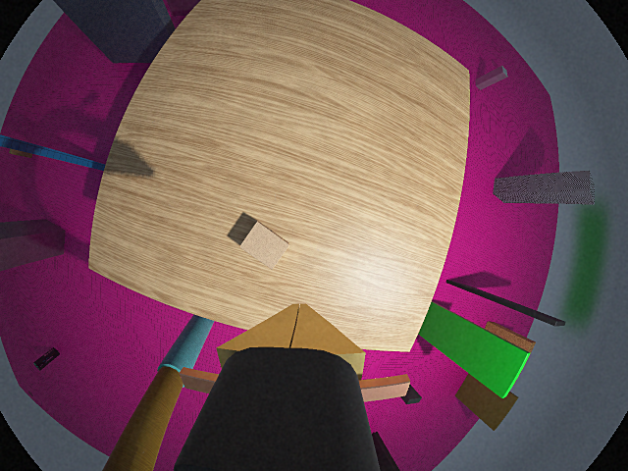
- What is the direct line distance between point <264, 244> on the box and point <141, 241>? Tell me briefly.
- The distance is about 0.304 m.
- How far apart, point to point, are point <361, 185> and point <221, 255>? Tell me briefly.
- Roughly 0.351 m.
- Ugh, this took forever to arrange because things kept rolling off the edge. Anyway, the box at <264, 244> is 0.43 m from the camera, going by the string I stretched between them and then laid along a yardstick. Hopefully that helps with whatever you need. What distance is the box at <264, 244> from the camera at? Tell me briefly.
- From what you told me, 0.43 m.
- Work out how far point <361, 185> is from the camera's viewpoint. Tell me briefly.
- It's 0.503 m away.
